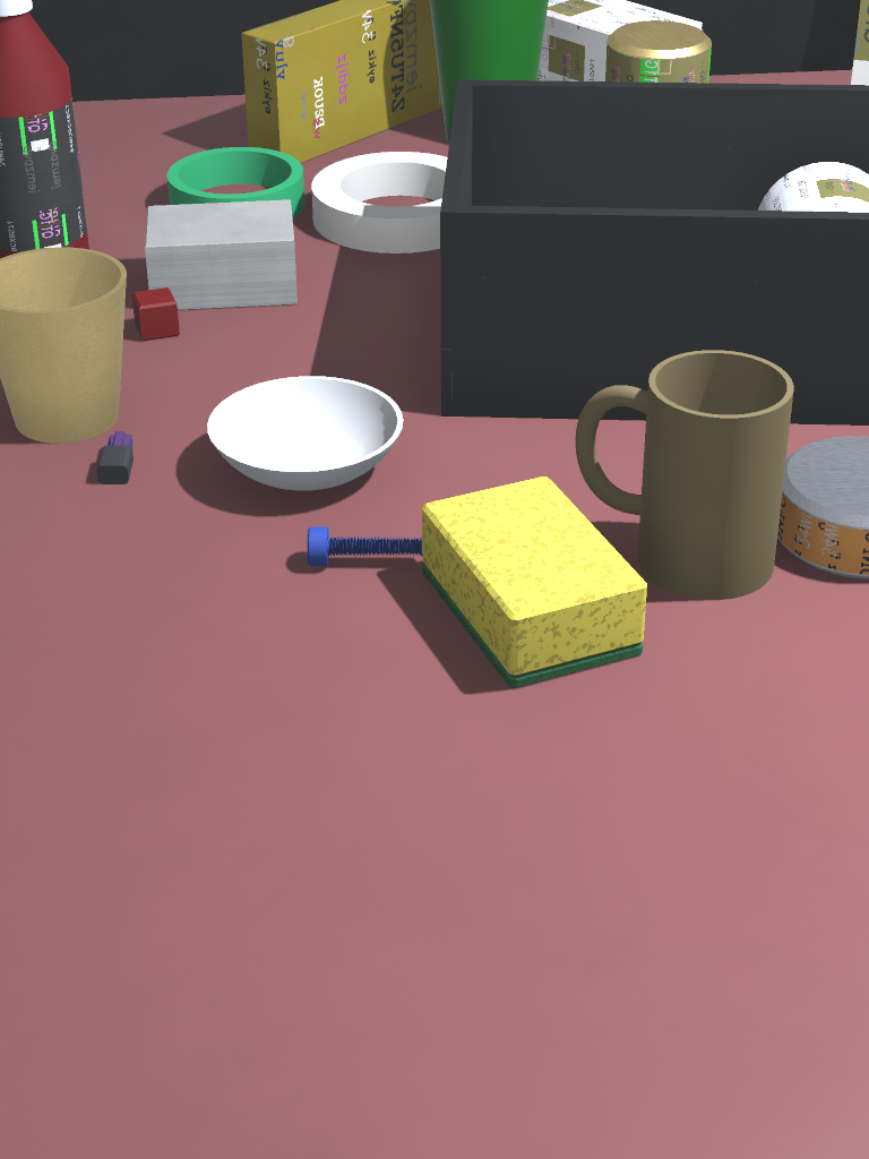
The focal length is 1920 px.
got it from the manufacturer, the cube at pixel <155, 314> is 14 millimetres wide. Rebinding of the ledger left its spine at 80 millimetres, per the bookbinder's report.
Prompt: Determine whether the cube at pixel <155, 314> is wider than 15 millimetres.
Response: no

